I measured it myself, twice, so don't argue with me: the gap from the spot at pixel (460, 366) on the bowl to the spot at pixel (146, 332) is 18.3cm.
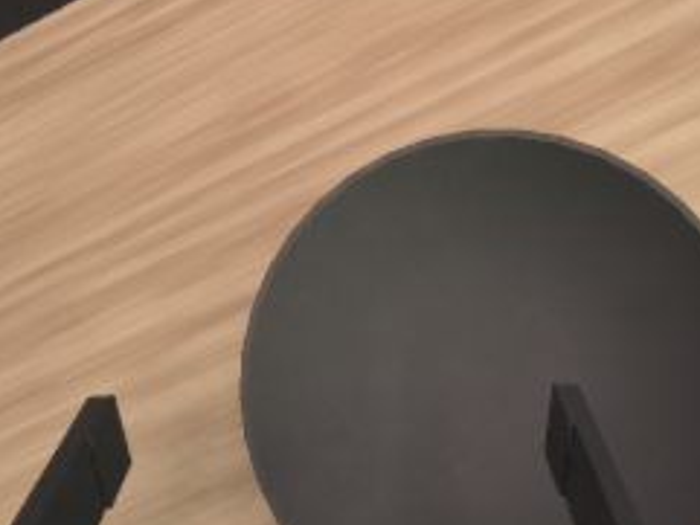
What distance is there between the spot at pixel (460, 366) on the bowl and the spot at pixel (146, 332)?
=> 18.3cm
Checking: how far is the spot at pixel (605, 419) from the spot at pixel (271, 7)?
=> 30.2cm
